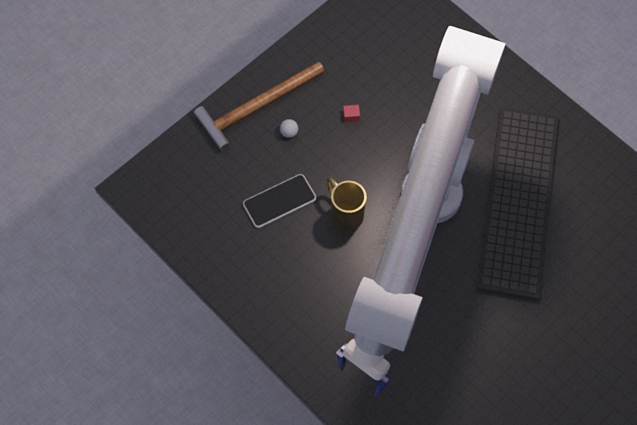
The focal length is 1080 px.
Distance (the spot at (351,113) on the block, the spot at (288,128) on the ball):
14 centimetres
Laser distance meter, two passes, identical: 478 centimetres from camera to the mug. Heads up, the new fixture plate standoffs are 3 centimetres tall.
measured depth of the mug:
478 centimetres
